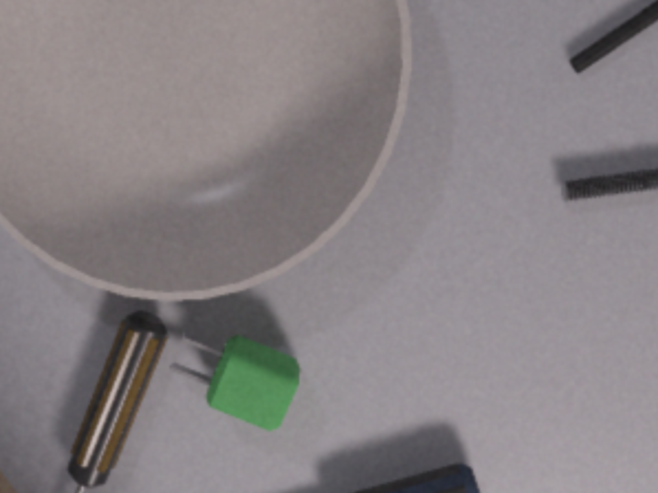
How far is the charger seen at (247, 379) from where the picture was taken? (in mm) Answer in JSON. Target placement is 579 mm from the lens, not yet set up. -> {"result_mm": 383}
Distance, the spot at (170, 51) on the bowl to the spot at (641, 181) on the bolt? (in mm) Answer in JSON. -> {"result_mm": 174}
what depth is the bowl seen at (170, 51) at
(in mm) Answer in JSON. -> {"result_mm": 384}
